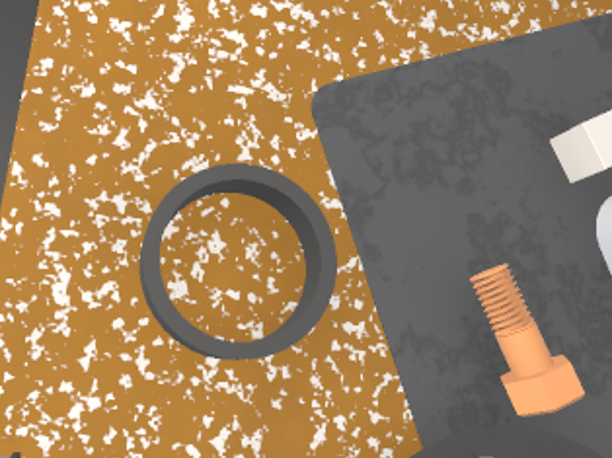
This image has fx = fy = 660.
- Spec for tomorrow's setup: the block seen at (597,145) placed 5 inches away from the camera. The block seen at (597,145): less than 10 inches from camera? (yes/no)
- no
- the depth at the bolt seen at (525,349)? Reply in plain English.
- Estimated at 13 inches.
